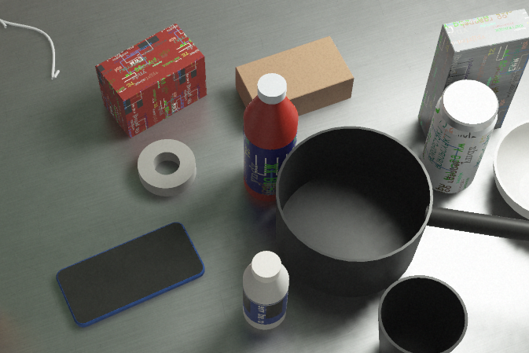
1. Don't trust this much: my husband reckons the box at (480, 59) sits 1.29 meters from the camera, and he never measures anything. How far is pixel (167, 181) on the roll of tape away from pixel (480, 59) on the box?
Around 0.381 meters, point to point.
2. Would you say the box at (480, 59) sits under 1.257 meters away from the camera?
yes
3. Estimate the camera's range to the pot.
Estimated at 1.141 meters.
